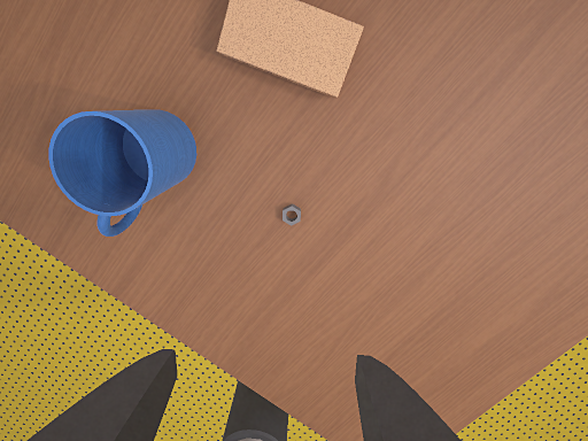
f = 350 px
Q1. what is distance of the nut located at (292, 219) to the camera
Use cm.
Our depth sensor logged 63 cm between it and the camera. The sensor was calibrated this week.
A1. The camera is 63 centimeters from the nut located at (292, 219).

